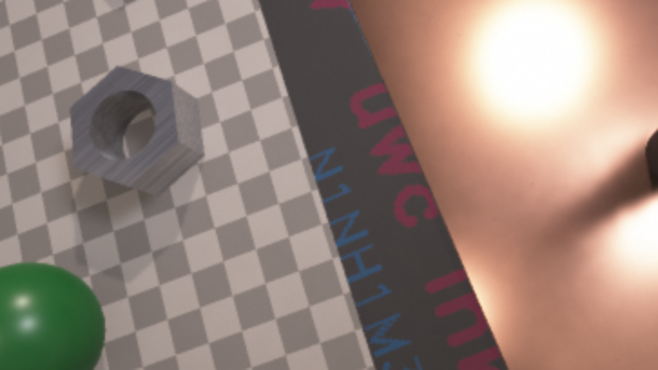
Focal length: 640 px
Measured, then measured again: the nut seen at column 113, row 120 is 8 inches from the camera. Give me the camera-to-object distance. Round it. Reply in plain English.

The depth of the nut seen at column 113, row 120 is 8 inches.

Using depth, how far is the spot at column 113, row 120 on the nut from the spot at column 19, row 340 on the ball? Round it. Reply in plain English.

The spot at column 113, row 120 on the nut and the spot at column 19, row 340 on the ball are 3 inches apart.

